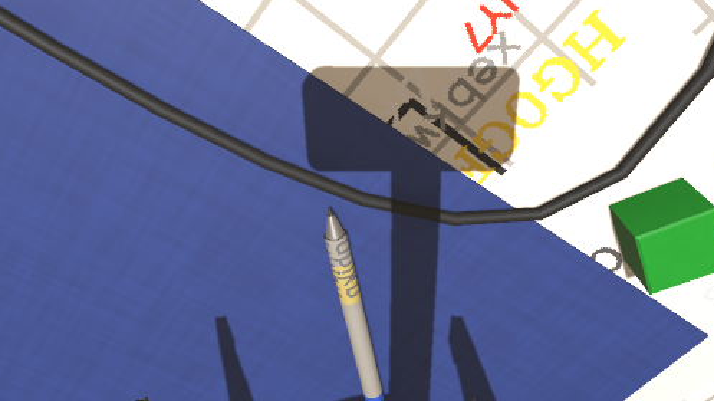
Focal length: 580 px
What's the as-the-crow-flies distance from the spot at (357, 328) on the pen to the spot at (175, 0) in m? 0.118 m
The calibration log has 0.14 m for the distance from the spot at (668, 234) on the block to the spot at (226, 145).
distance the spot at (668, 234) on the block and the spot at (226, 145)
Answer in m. 0.14 m
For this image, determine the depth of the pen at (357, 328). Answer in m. 0.212 m
